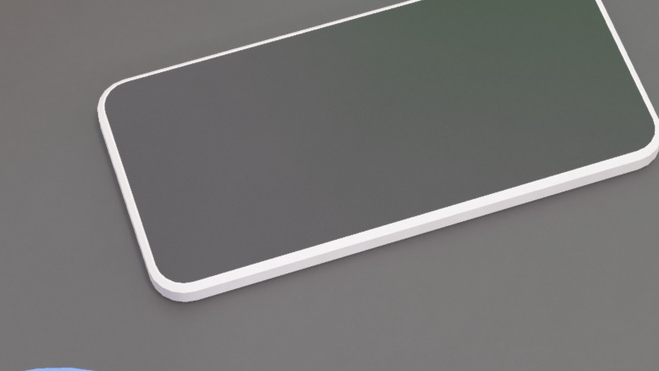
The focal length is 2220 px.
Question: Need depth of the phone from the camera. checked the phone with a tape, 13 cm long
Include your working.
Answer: Actual size: about 13.0 cm (given)
Opposite edges: (124, 200), (625, 51)
Size in pixels = sqrt((625 - 124)^2 + (200 - 51)^2) = 523 px
Distance from the camera = focal length * actual size / size in pixels = 2220 * 13.0 / 523 = 55.2 cm
